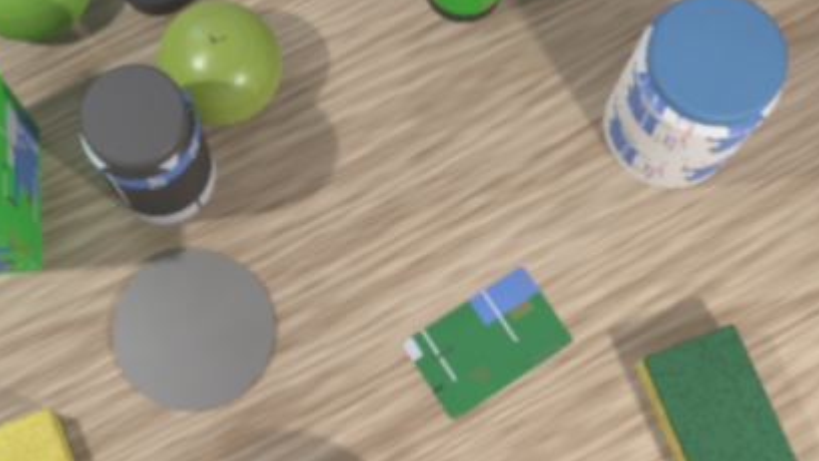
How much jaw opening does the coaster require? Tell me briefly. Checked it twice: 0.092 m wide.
0.092 m wide.
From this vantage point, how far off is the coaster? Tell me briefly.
The depth is 0.784 m.
